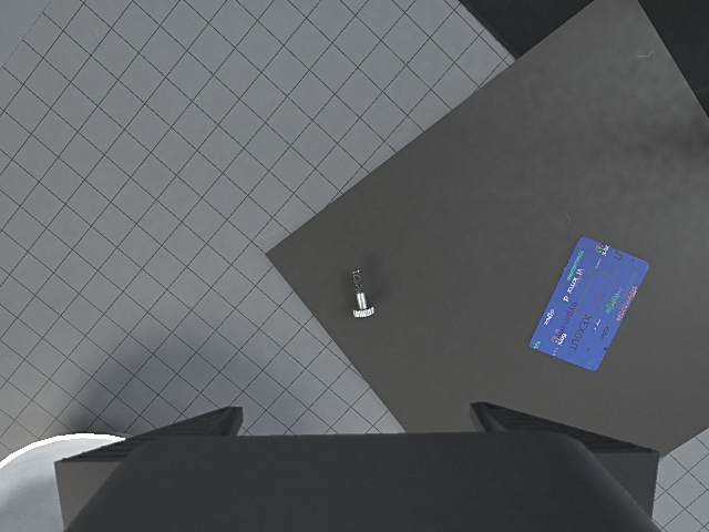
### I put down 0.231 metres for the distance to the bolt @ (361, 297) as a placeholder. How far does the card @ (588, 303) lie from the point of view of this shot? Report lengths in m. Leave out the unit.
0.311

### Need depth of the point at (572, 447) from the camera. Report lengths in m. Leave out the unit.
0.09

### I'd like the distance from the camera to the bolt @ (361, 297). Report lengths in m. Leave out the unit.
0.302

